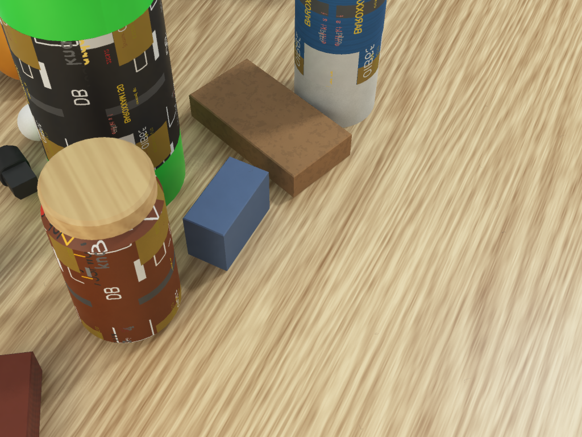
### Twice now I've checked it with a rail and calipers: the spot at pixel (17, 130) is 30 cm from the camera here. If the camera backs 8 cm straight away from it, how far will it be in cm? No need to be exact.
38 cm.

